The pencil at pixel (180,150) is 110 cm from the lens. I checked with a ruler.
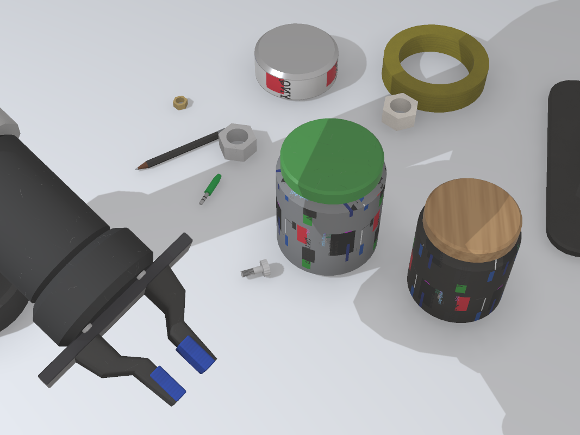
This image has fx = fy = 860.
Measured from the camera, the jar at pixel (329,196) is 87.8 cm away.
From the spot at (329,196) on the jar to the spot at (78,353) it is 41.2 cm.
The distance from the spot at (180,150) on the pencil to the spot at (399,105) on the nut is 29.8 cm.
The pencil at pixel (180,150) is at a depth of 110 cm.
